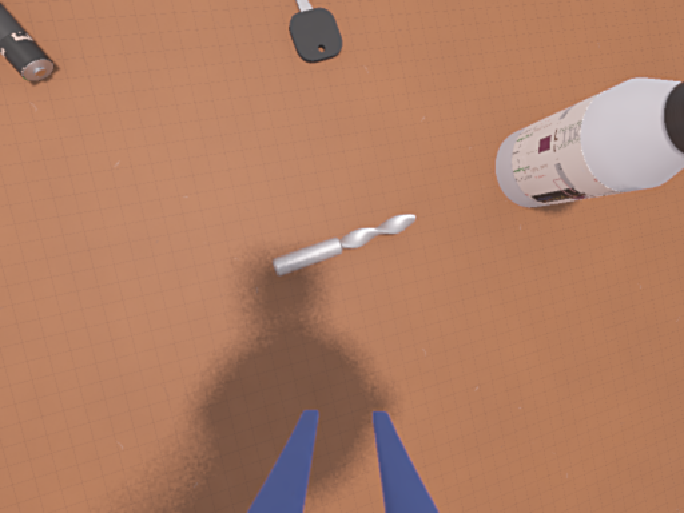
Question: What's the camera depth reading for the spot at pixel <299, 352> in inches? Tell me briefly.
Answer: About 8.1in from the camera.

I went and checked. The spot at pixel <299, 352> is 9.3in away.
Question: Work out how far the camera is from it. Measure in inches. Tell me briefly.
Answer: Using the given value, 9.3in.

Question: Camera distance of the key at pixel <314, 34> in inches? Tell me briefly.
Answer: It's 9.2in away.

